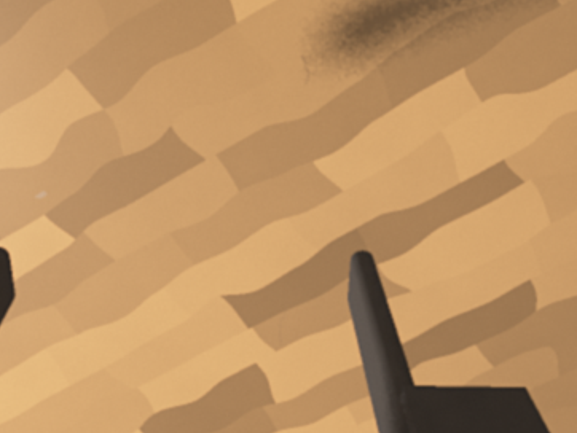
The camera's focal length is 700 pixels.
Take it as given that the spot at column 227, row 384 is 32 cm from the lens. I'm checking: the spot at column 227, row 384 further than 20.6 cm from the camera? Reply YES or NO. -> YES
